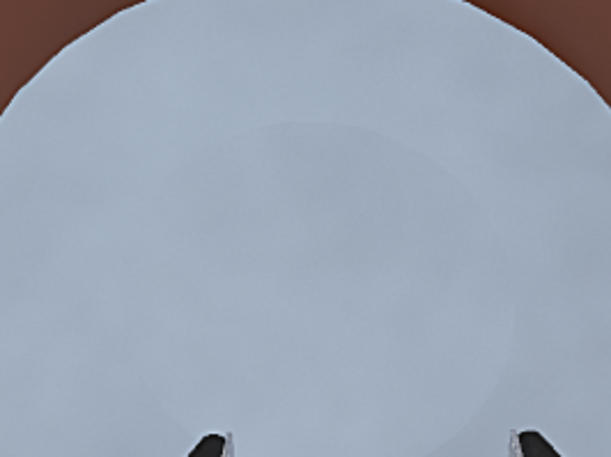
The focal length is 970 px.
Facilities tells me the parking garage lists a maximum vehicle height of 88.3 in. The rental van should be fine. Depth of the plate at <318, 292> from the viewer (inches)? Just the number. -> 9.6
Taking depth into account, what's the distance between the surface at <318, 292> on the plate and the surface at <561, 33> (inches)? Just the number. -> 3.4
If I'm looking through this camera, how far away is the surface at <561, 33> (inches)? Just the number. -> 8.5
